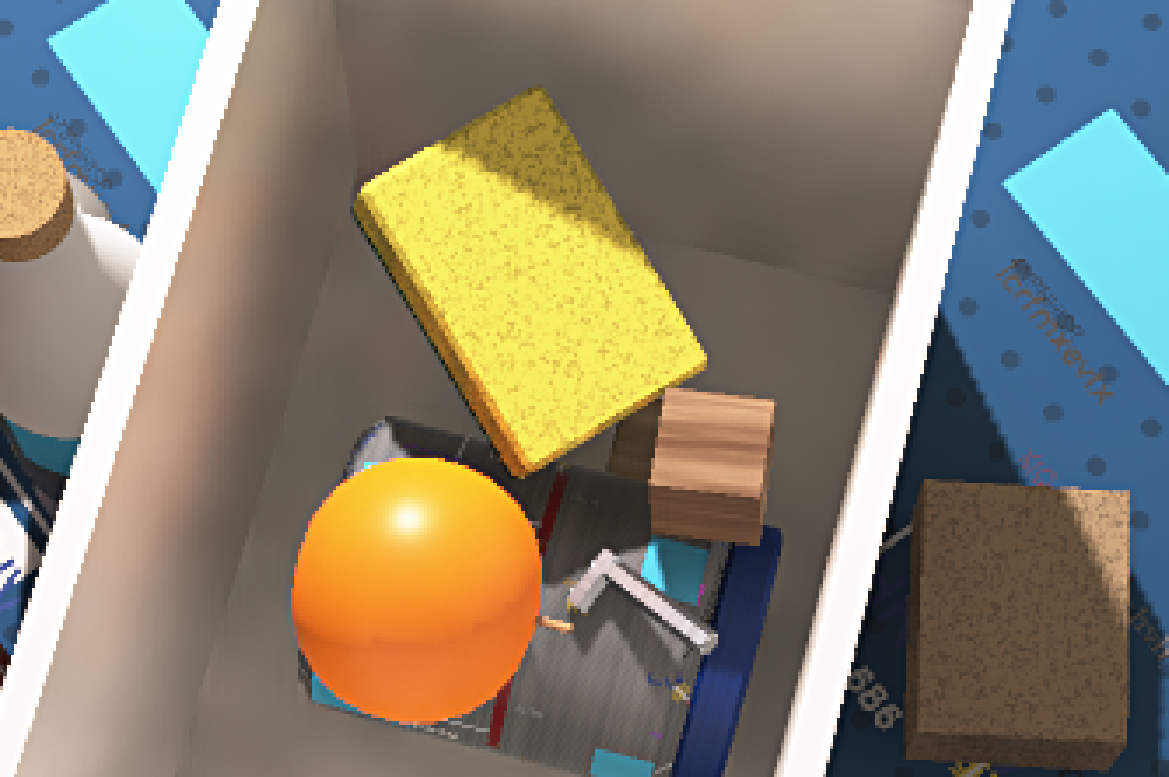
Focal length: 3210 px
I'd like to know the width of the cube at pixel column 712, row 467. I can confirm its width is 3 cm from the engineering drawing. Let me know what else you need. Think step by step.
True size = 3.0 cm (as stated)
No estimate is needed, so the answer is 3.0 cm.
